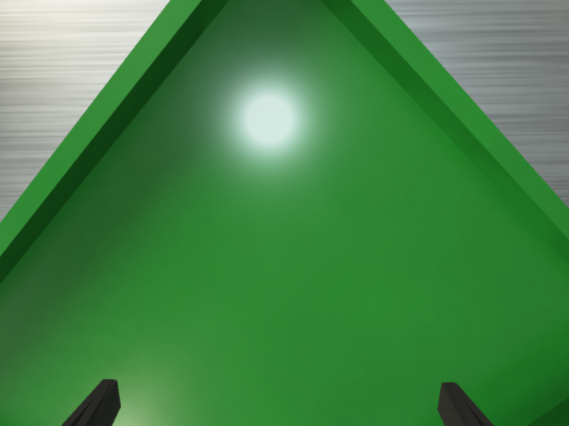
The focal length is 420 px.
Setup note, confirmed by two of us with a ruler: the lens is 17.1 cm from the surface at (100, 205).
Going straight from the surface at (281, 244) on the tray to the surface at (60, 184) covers 8.8 cm.
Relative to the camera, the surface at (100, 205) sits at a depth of 17.1 cm.
